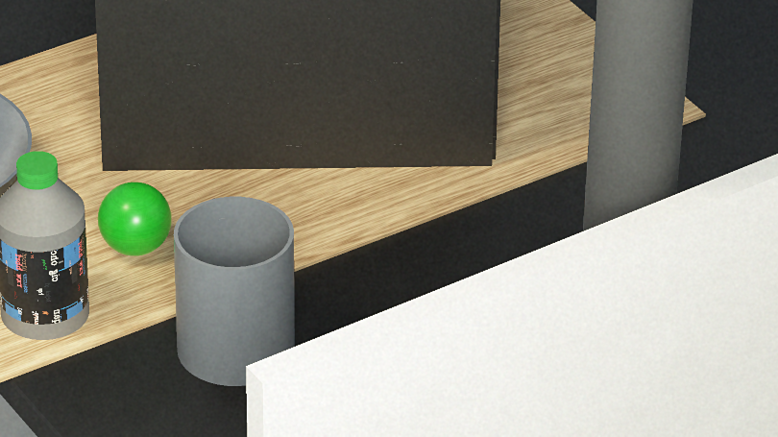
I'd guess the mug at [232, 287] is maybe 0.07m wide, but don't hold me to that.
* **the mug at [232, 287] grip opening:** 0.09m
